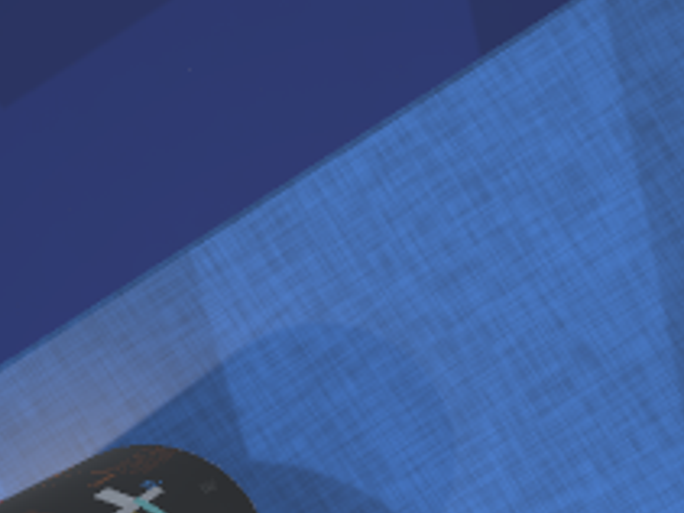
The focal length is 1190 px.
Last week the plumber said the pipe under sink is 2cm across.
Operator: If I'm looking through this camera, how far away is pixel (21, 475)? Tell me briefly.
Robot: Approximately 33.2cm.
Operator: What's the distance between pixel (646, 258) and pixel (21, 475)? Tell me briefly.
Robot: About 17.9cm apart.
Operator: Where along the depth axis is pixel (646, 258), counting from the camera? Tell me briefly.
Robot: Roughly 31.1cm from the viewpoint.
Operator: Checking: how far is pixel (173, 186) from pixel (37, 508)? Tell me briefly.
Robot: About 86cm apart.
